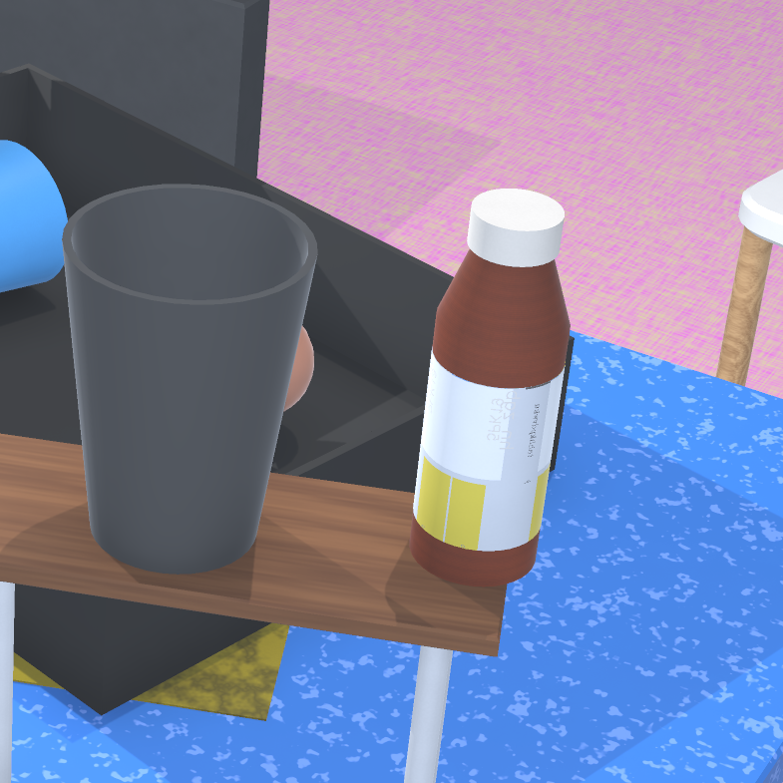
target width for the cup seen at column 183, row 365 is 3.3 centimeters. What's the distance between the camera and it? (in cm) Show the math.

Physical size ~ 7.2 cm
Edge pixels: (77, 388), (292, 367)
Size in pixels = sqrt((292 - 77)**2 + (388 - 367)**2) = 216 px
Focal length ~ 2520 px
Distance from the camera = focal length * physical size / size in pixels = 2520 * 7.2 / 216 = 84.0 cm
